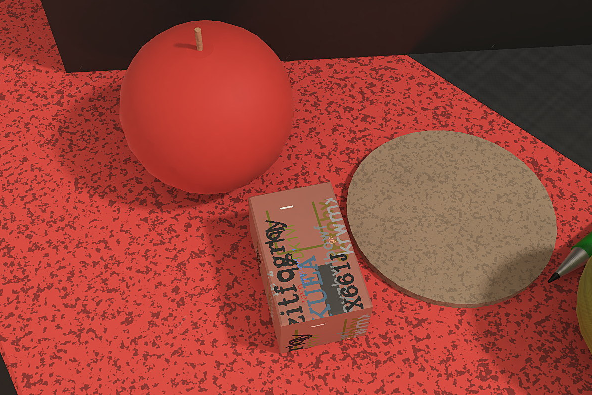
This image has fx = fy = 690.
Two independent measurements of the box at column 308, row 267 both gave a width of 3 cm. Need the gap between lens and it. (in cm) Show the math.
Actual size = 3.0 cm (your figure)
Endpoints: (262, 277), (354, 254)
Size in pixels = √((354 - 262)² + (277 - 254)²) = 95 px
Distance = focal length · actual size / size in pixels = 690 · 3.0 / 95 = 21.8 cm
